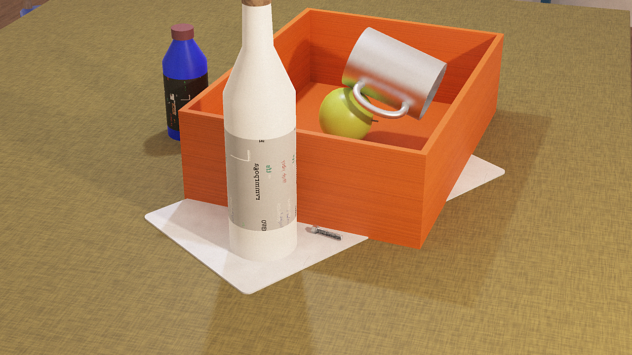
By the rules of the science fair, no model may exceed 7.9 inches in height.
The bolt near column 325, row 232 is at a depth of 42.4 inches.
